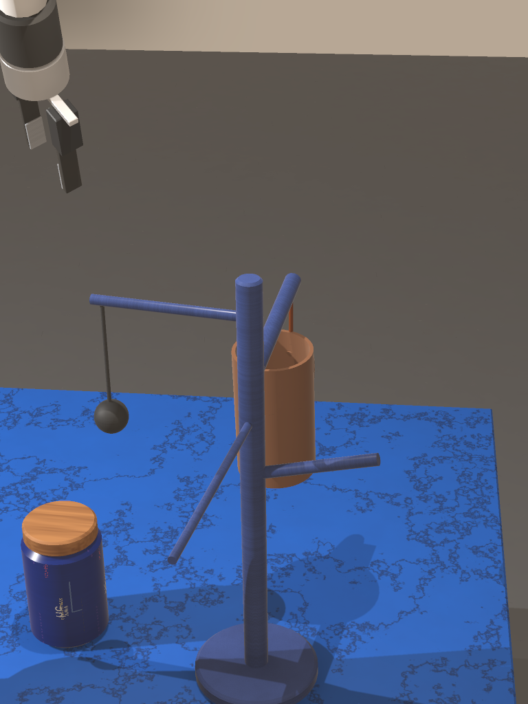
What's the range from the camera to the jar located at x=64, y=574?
approximately 110.5cm

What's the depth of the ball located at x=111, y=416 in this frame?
approximately 102.1cm

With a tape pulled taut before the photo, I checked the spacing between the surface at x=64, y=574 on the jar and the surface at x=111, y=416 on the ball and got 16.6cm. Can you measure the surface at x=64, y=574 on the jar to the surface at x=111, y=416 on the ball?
16.6cm

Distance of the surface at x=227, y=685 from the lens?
approximately 108.9cm

